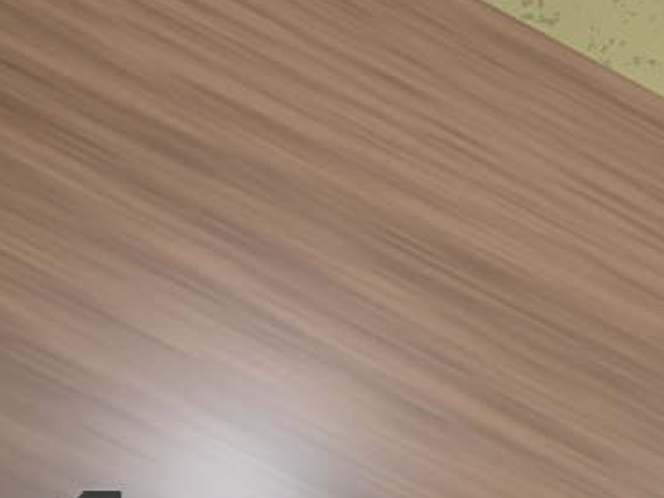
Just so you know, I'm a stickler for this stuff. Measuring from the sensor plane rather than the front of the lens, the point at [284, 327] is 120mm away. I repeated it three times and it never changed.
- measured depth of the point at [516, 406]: 122mm
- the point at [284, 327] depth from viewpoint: 120mm
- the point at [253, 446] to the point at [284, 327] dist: 19mm
